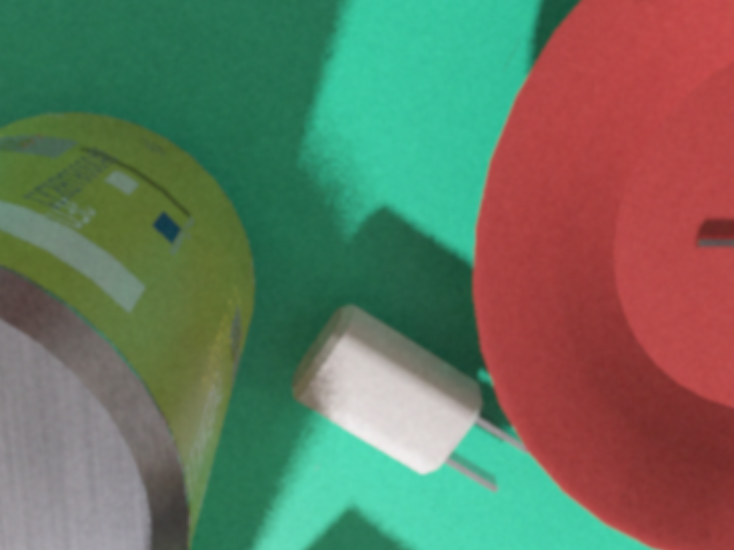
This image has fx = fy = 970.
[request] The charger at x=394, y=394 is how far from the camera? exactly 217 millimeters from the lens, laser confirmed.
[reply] According to the information above, 217 millimeters.
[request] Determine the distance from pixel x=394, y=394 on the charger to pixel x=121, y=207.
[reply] Straight line: 84 millimeters.
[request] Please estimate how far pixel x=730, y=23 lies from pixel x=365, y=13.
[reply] I get 76 millimeters.
